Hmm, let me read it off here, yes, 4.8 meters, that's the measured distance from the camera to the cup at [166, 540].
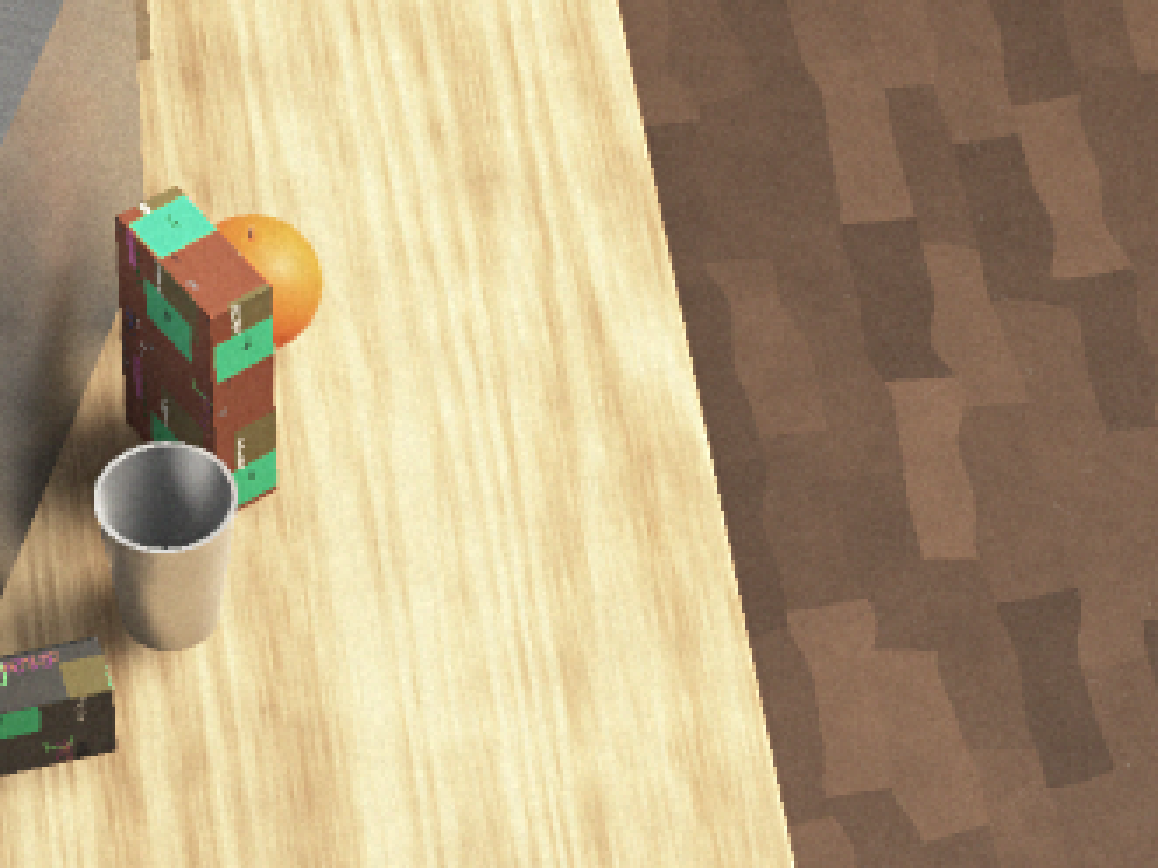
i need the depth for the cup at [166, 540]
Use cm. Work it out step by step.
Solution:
Distance from the camera = 480.0 cm (from the question)
No estimate is needed, so the answer is 480.0 cm.
